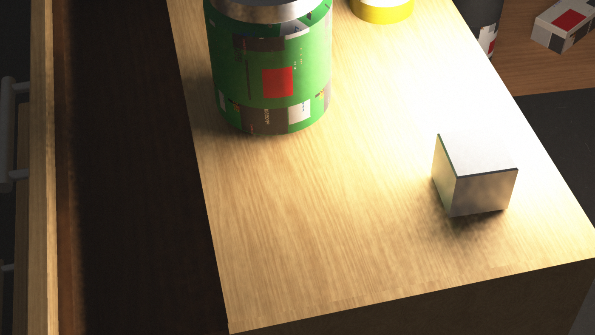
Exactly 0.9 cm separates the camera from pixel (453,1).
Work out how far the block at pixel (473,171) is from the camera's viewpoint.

0.402 m

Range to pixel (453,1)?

About 0.897 m, going by the photo. Is 0.9 cm a typo?

